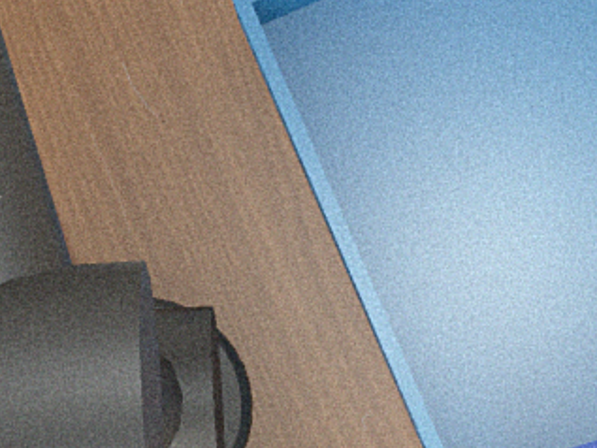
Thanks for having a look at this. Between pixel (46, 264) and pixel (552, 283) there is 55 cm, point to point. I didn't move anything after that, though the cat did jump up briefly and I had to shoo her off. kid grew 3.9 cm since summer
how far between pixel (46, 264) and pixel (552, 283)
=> 55 cm
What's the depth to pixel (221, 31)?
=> Depth: 133.8 cm.
